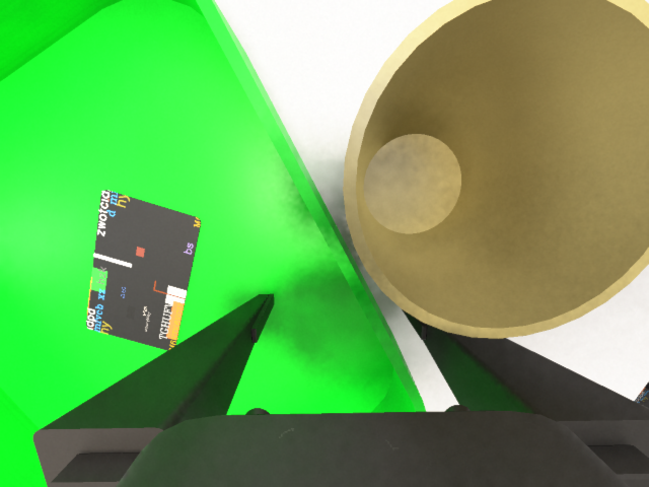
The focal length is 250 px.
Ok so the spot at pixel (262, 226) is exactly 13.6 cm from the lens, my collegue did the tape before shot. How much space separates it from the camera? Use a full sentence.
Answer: Relative to the camera, the spot at pixel (262, 226) sits at a depth of 13.6 cm.
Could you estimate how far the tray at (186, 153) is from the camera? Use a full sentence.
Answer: The z-distance from the camera to the tray at (186, 153) is 12.8 cm.
